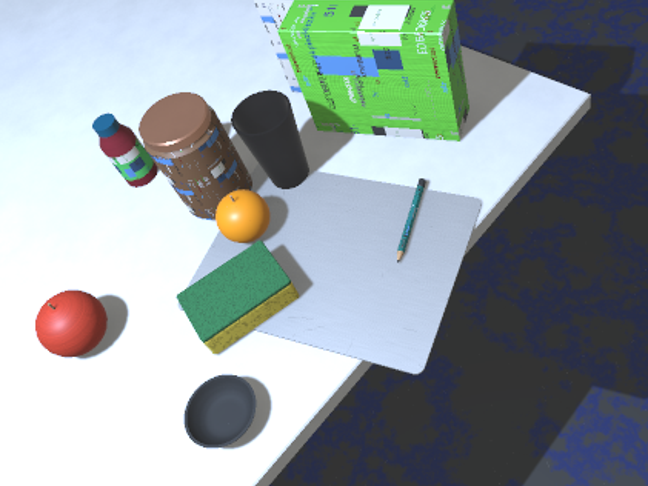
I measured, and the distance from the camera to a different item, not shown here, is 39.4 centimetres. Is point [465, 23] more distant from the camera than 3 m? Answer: no
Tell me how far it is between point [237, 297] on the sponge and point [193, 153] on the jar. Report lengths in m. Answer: 0.17 m
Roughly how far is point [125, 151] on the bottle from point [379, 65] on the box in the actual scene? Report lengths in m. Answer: 0.35 m
